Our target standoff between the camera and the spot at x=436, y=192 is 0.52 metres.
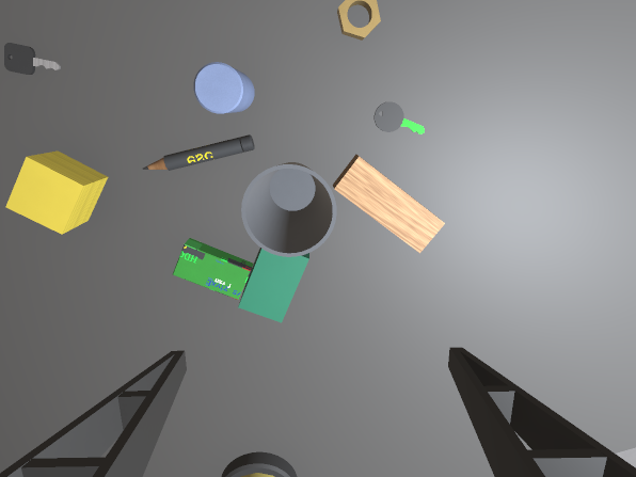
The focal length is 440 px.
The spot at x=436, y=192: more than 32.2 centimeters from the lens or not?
Yes
